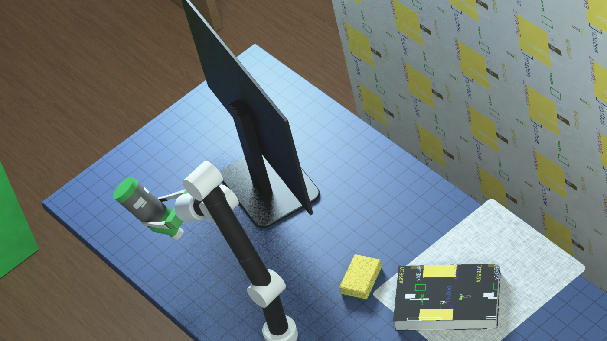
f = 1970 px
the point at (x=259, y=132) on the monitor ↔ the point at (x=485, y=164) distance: 0.8 m
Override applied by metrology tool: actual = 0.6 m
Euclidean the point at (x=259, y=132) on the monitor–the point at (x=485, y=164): 0.6 m
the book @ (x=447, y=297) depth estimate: 3.3 m
